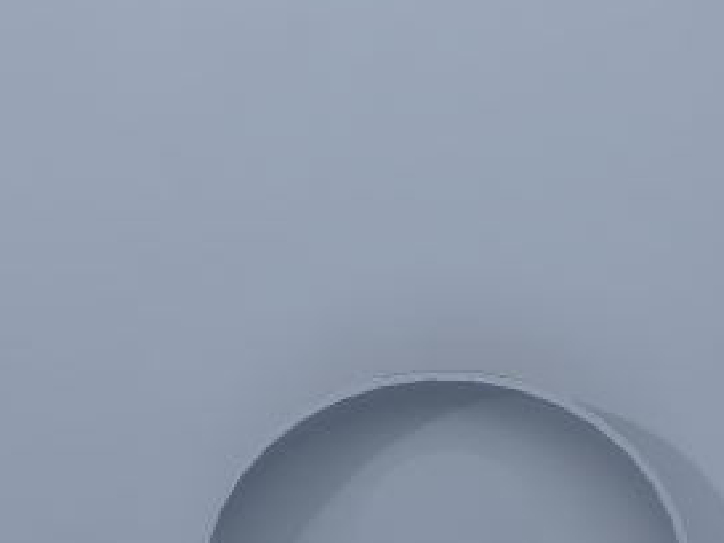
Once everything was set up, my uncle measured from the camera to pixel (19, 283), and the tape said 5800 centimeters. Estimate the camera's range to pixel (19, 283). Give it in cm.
That 5800 centimeters doesn't fit this picture. I'd estimate 41 centimeters.

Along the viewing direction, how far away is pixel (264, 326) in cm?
40.5 centimeters

